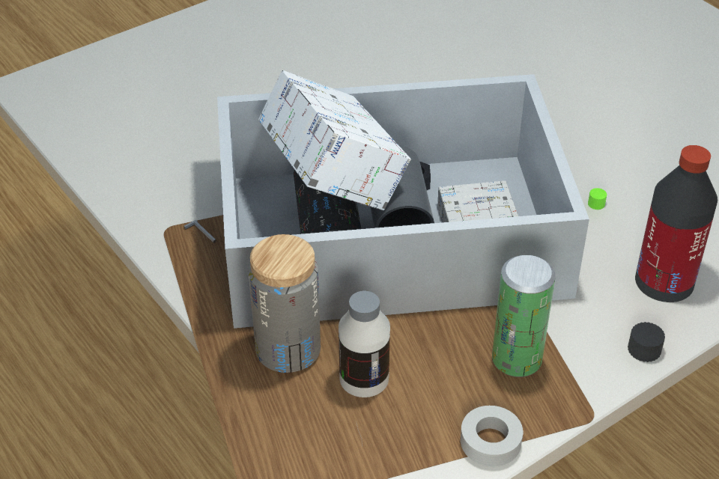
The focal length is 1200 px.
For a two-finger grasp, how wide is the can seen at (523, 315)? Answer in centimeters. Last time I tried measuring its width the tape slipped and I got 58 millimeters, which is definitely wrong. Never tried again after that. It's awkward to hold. 5.2 cm.
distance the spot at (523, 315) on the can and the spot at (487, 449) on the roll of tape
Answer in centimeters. 13.6 cm.
